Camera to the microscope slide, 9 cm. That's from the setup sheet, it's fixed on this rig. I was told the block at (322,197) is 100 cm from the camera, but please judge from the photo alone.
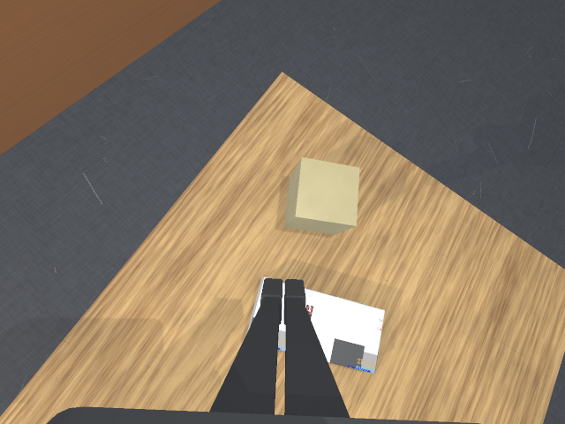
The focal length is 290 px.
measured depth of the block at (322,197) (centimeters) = 24
